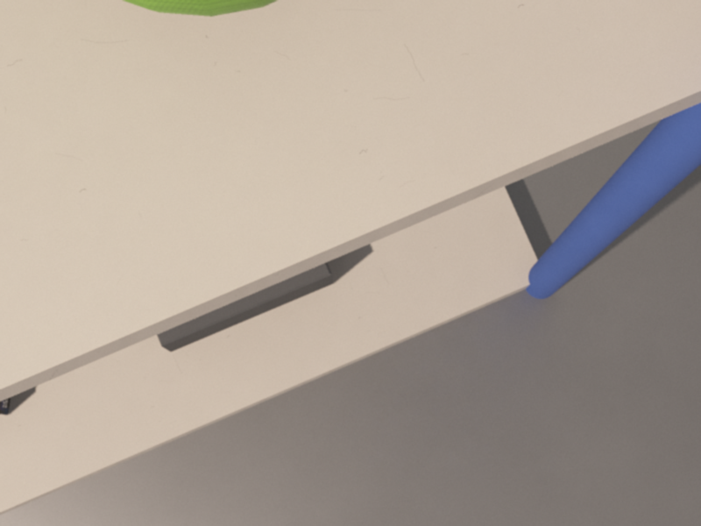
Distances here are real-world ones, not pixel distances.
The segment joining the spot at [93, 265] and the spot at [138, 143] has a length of 2.3cm.
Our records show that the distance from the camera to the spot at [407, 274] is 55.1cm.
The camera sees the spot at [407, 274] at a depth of 55.1cm.
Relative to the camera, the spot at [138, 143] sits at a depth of 25.9cm.
